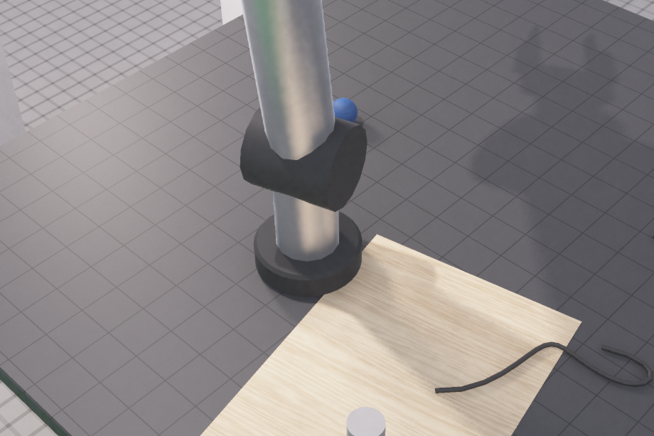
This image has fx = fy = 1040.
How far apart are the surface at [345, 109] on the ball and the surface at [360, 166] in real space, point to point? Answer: 269 mm
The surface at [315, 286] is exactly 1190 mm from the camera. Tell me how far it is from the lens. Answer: 1190 mm
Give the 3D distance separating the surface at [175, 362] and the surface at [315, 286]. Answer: 181 mm
